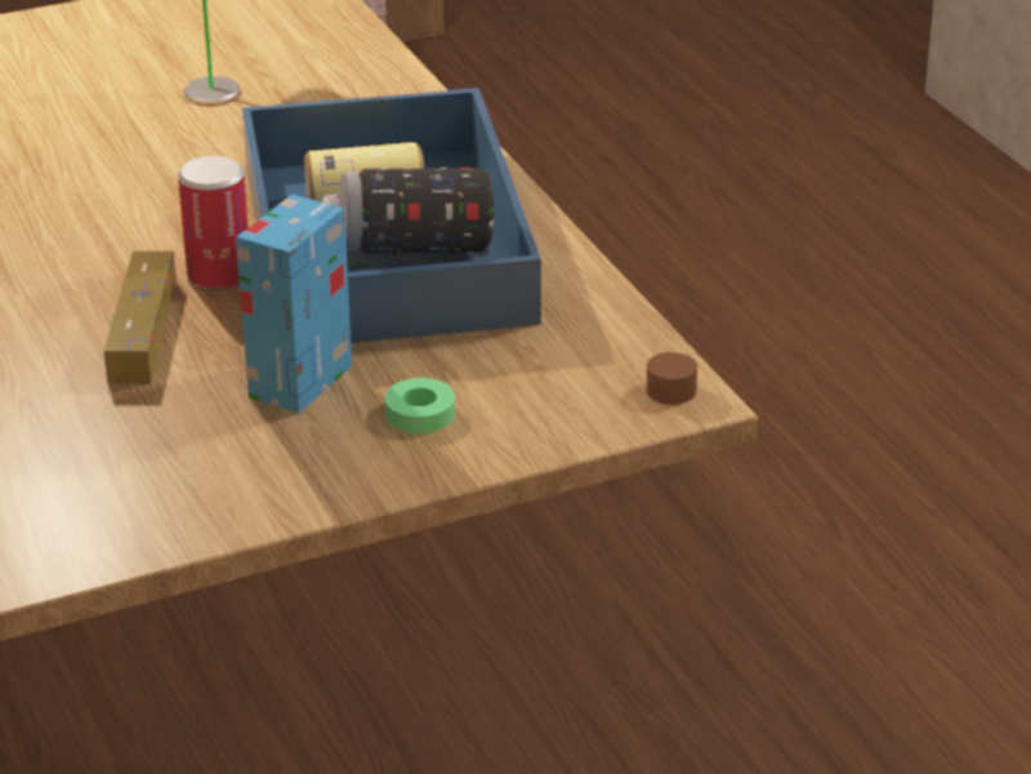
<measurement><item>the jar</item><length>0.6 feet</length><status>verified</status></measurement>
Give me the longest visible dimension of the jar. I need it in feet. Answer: 0.6 feet.
